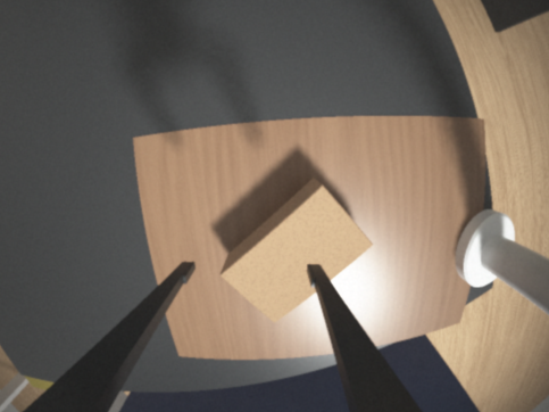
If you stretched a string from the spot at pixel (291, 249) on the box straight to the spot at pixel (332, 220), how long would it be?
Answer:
About 37mm.
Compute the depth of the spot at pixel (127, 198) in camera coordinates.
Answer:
About 230mm.
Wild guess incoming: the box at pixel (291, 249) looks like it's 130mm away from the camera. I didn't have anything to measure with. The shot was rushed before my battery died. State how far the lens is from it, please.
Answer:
About 196mm.
